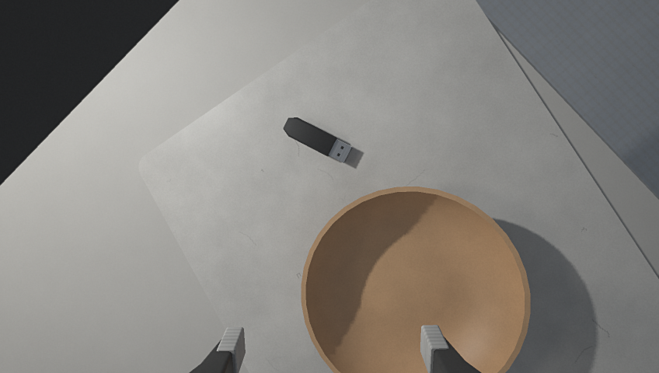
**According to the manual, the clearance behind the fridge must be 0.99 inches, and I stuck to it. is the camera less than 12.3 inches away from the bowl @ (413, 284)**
Yes

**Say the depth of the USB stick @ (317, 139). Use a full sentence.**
The camera sees the USB stick @ (317, 139) at a depth of 10.2 inches.

